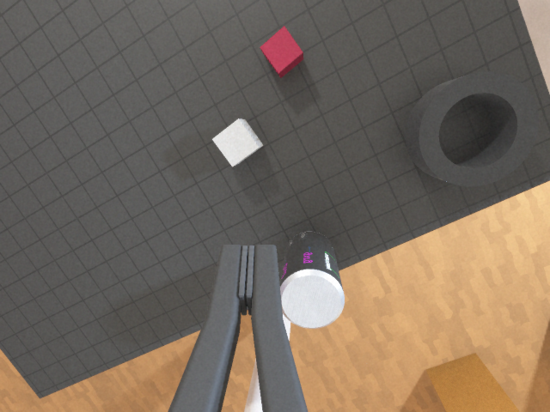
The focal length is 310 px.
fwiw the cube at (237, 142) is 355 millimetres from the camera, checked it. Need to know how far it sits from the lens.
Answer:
355 millimetres
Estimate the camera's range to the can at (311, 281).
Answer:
299 millimetres
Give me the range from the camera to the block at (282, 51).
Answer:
332 millimetres
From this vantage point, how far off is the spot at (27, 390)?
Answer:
1478 millimetres
